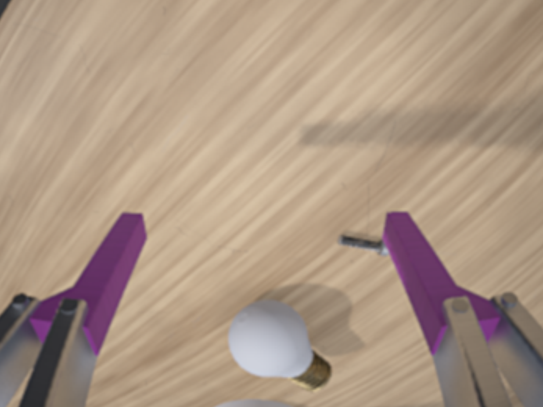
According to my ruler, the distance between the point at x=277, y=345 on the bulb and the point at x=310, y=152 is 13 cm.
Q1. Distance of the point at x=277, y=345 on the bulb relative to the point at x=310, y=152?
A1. I get 13 cm.

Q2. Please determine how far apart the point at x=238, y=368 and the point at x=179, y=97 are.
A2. It comes to 25.4 cm.

